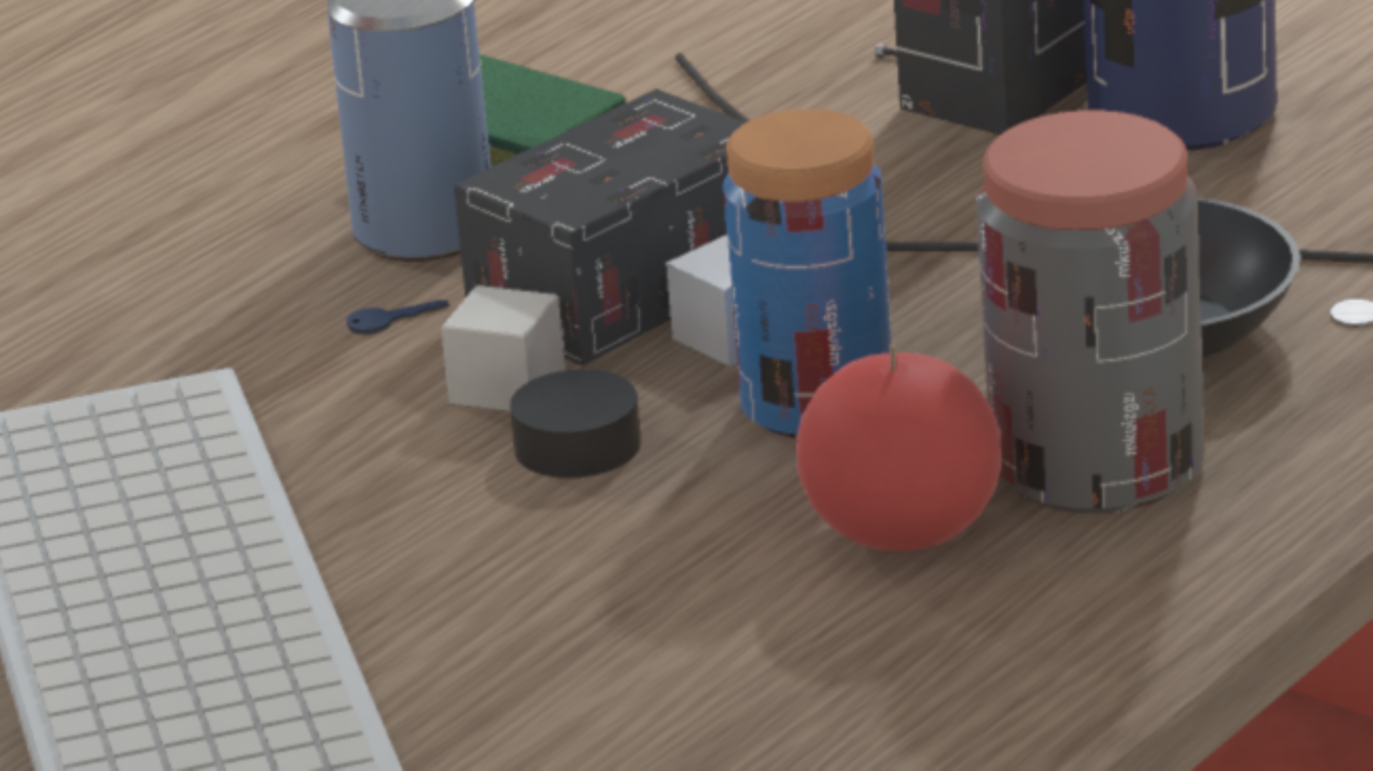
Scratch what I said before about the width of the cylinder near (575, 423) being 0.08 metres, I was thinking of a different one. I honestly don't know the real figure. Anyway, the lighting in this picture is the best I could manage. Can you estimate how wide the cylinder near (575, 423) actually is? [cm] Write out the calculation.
Distance ≈ 204.6 cm
Edges: (512, 429), (638, 417)
Size in pixels = √((638 - 512)² + (429 - 417)²) = 127 px
Focal length ≈ 4930 px
Actual size = distance · size in pixels / focal length = 204.6 · 127 / 4930 = 5.3 cm
